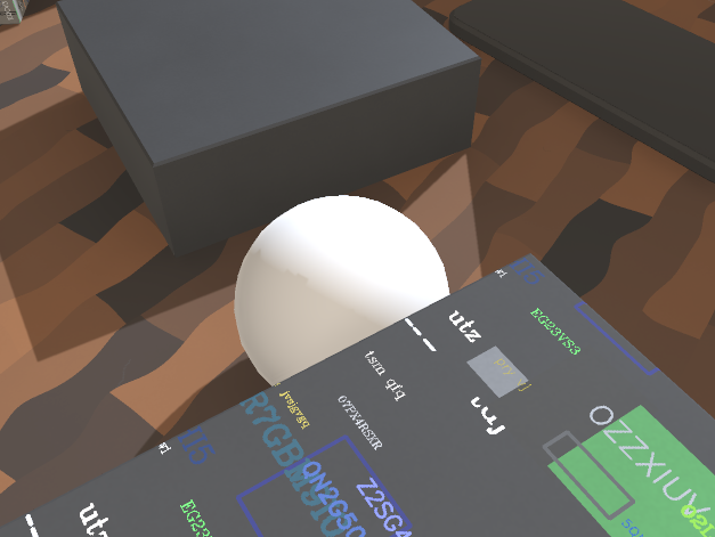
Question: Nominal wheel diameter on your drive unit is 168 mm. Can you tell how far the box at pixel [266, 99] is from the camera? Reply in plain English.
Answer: The camera is separated from the box at pixel [266, 99] by 254 mm.

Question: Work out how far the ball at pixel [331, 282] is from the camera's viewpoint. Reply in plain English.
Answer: The camera is separated from the ball at pixel [331, 282] by 182 mm.

